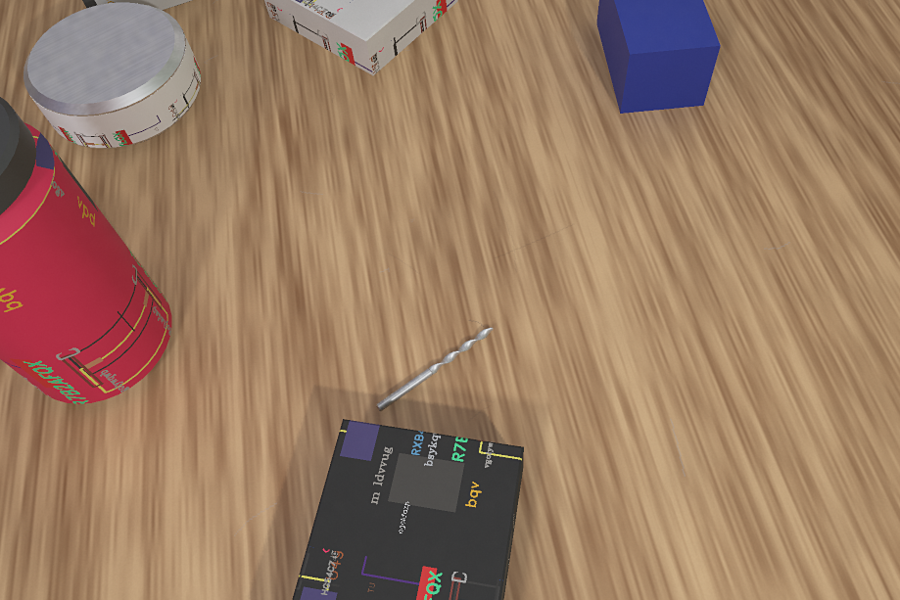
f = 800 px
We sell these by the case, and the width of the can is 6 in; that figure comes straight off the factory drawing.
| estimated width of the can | 6 in |
